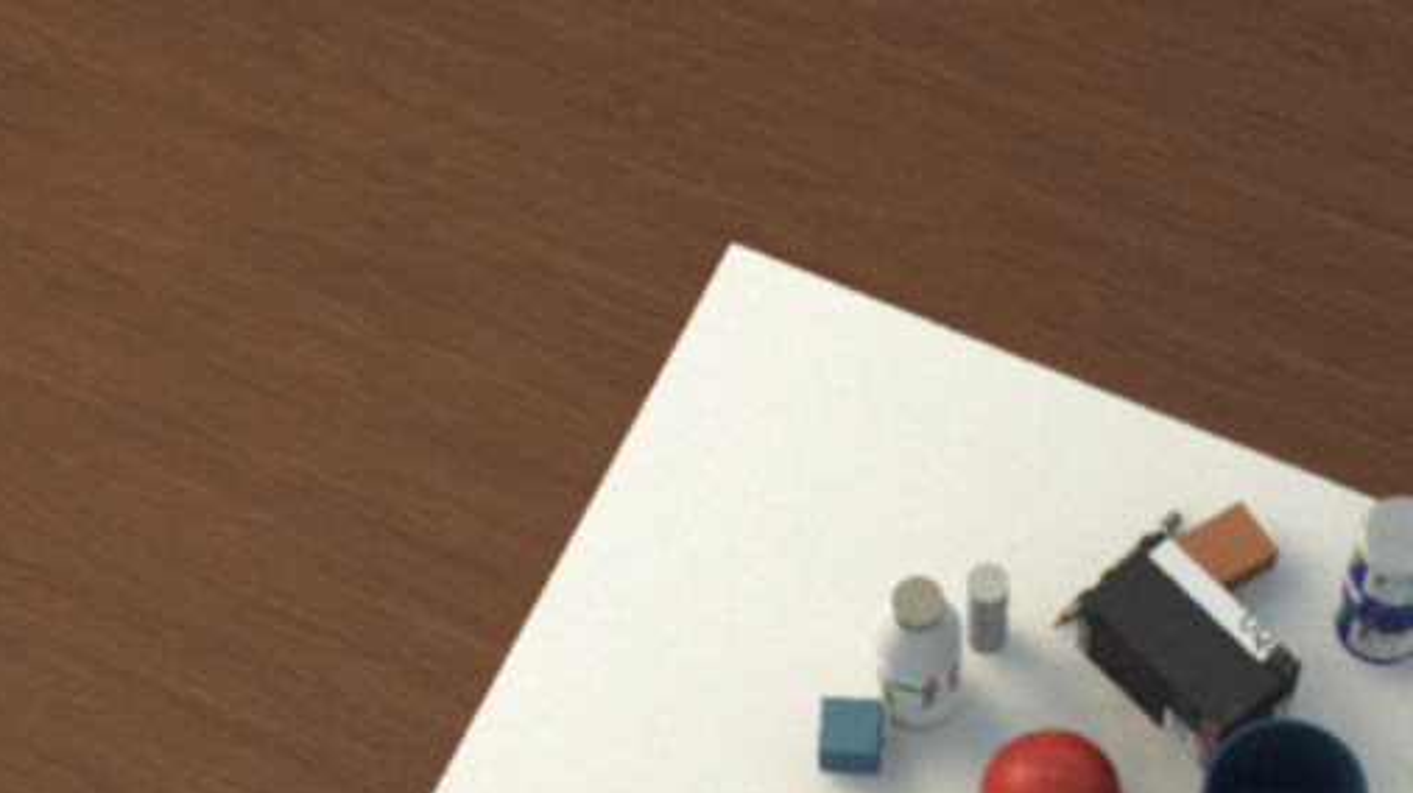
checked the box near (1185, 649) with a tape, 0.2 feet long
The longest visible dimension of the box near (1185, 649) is 0.2 feet.
